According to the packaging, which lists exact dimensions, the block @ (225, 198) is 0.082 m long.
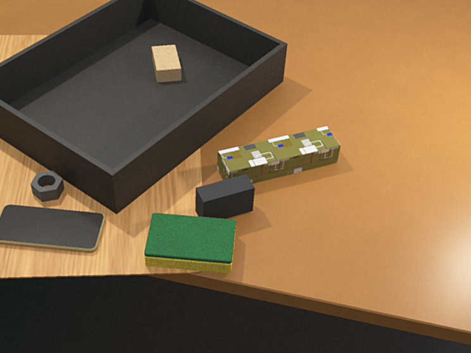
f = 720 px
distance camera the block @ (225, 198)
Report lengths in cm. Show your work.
True size ≈ 8.2 cm, as given
Opposite edges: (196, 207), (254, 191)
Size in the image = √((254 - 196)² + (207 - 191)²) = 60 px
Distance from the camera = focal length · true size / size in the image = 720 · 8.2 / 60 = 98.4 cm
